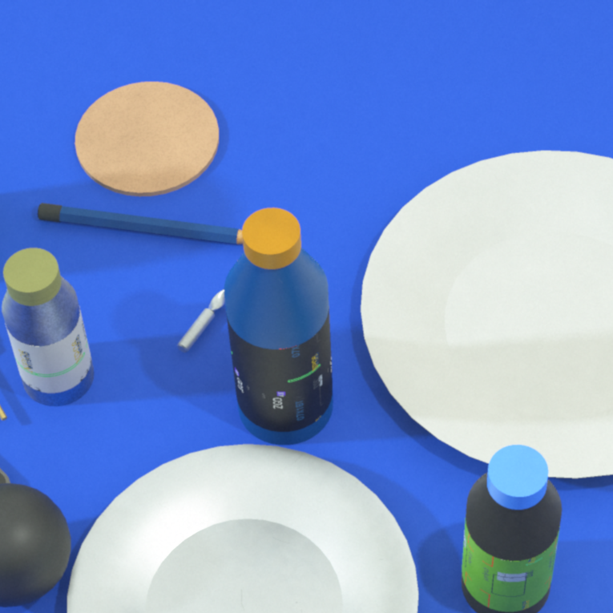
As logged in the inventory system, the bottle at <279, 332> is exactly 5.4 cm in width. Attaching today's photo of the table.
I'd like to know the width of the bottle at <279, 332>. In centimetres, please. 5.4 cm
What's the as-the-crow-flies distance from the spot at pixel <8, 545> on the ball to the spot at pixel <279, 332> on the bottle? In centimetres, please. roughly 17.9 cm
